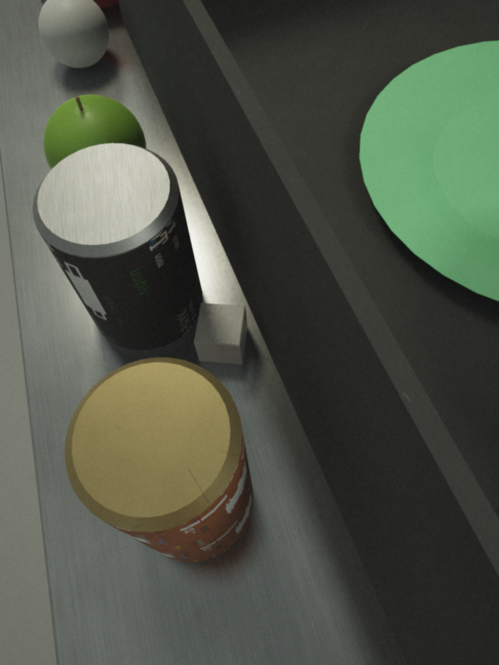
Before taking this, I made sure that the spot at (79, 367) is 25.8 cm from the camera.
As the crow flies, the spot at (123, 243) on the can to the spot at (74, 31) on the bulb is 21.3 cm.
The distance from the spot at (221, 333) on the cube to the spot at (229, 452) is 10.1 cm.
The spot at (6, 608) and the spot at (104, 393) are 72.6 cm apart.
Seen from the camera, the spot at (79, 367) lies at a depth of 25.8 cm.
